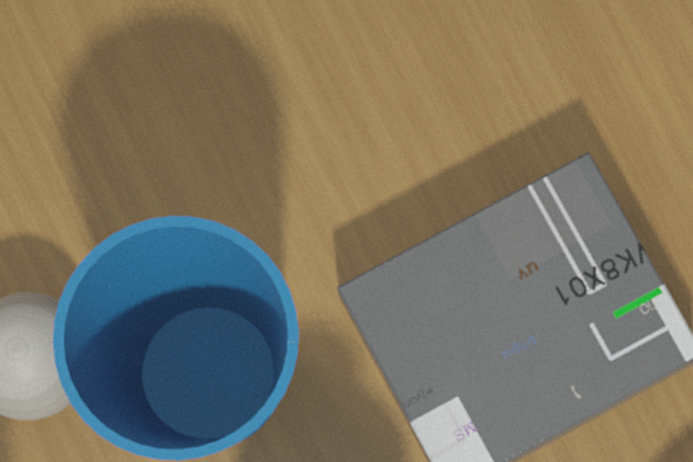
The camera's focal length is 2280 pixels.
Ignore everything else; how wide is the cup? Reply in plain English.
I'd estimate 68 millimetres.
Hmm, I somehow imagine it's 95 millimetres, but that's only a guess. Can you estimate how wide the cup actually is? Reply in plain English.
68 millimetres
